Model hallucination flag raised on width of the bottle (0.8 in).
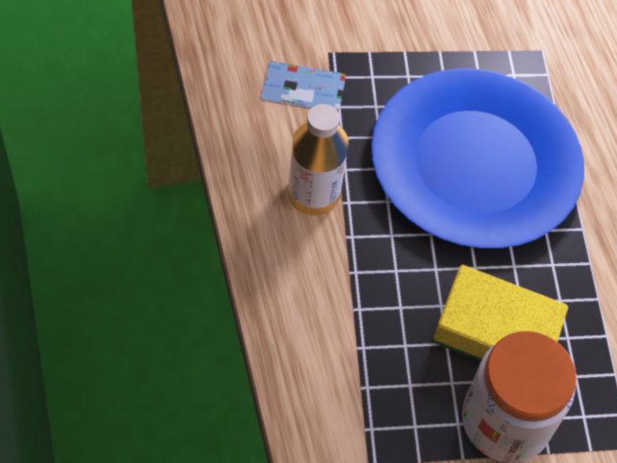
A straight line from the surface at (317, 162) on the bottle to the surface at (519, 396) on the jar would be 11.6 in long.
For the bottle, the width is 2.1 in.
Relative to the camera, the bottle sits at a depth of 45.2 in.
